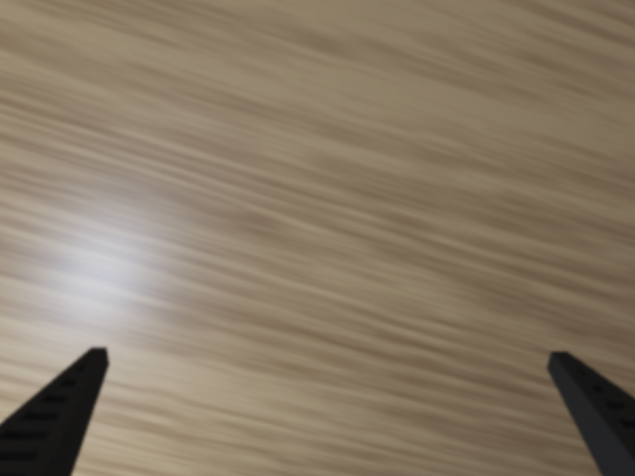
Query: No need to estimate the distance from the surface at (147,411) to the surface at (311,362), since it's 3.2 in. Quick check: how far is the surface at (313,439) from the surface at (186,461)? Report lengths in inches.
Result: 2.5
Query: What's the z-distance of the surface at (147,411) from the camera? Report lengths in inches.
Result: 10.4
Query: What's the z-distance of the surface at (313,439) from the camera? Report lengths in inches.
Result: 10.9
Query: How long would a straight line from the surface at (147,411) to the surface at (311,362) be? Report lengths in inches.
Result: 3.2
